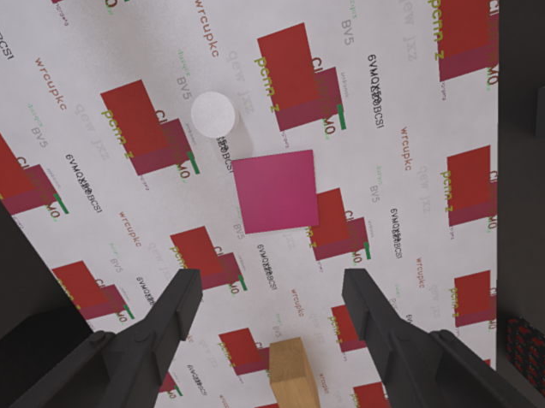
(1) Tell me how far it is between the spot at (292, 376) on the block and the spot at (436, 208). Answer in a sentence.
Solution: In the real scene, the spot at (292, 376) on the block and the spot at (436, 208) are separated by 0.282 m, point to point.
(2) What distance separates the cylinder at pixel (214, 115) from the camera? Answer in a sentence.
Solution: Seen from the camera, the cylinder at pixel (214, 115) lies at a depth of 0.234 m.
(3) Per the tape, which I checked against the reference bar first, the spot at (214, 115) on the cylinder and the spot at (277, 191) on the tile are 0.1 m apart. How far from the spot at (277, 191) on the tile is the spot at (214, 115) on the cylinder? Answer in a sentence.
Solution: The Euclidean distance from the spot at (214, 115) on the cylinder to the spot at (277, 191) on the tile measures 0.1 m.
